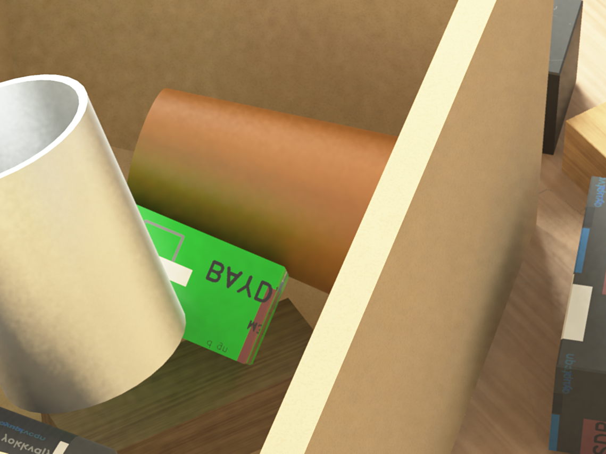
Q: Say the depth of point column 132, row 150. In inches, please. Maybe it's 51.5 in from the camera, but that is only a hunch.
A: 50.6
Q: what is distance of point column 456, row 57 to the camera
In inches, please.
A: 39.6
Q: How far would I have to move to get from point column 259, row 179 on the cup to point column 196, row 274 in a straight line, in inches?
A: 2.1
